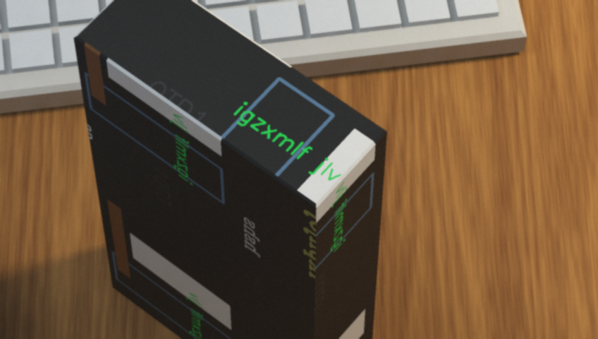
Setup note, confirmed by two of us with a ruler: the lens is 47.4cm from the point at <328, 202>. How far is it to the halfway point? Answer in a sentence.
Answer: That comes to 23.7cm.
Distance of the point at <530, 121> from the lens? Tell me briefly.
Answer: Depth: 62.7cm.
